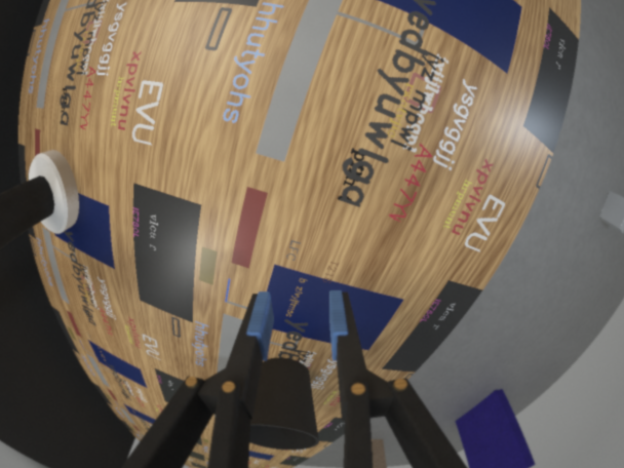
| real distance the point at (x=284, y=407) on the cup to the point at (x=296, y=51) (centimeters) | 27.7 |
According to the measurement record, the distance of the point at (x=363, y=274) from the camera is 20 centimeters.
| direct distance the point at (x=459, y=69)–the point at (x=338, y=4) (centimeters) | 9.3 |
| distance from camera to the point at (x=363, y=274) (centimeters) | 20 |
